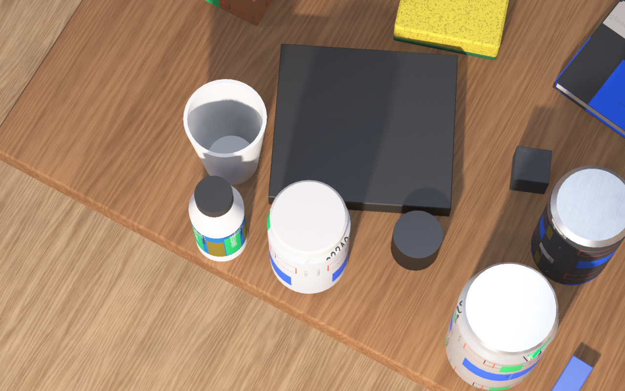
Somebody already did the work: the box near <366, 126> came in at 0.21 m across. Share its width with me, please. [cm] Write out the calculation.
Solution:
Real size = 21.0 cm (your figure)
Answer: 21.0 cm
